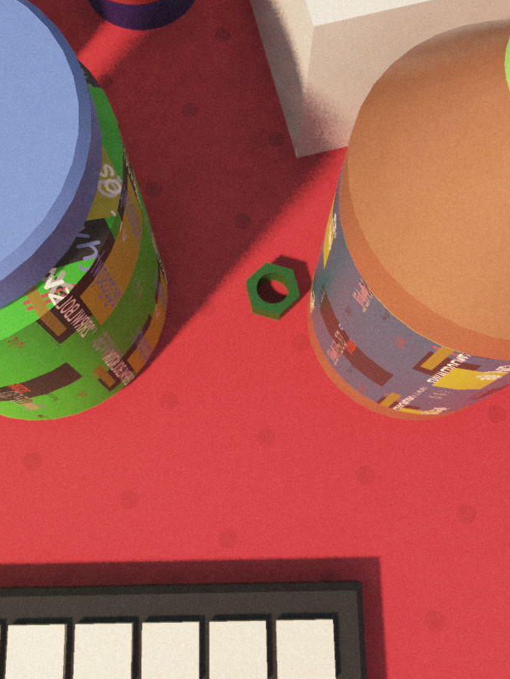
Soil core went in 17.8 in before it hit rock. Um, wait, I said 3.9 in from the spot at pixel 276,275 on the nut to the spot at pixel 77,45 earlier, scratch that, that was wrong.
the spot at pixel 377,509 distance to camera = 9.6 in.
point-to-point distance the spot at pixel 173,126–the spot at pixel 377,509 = 5.9 in.
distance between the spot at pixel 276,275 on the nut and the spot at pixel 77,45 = 4.6 in.
